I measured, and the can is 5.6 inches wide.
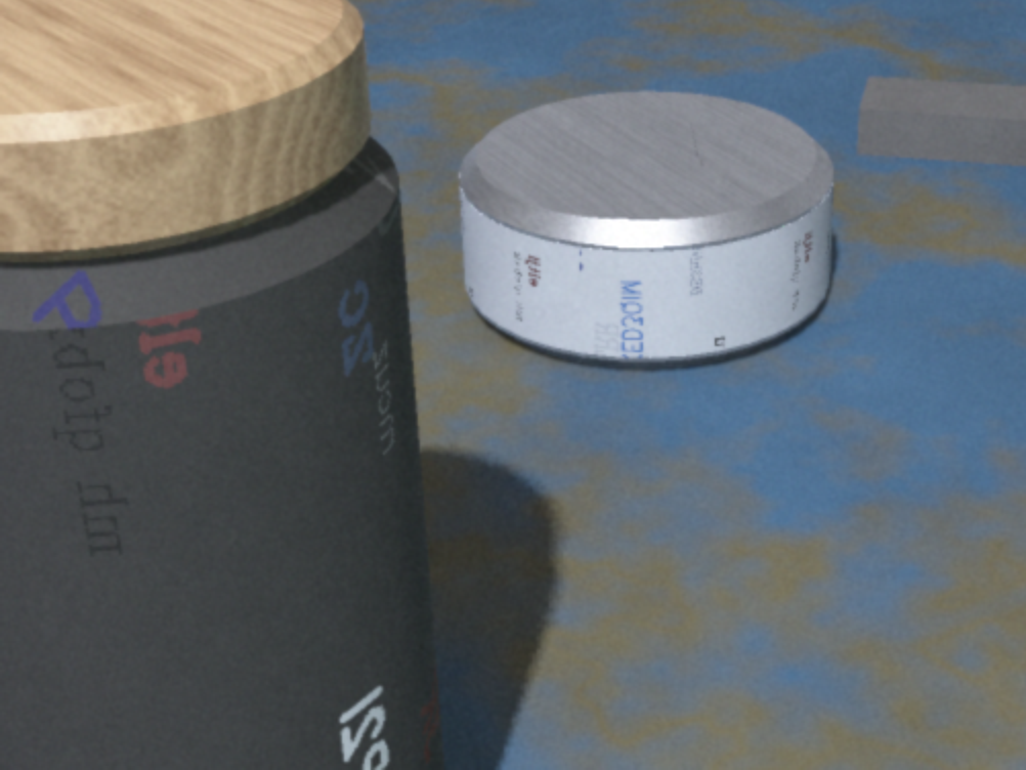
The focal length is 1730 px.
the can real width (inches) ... 5.6
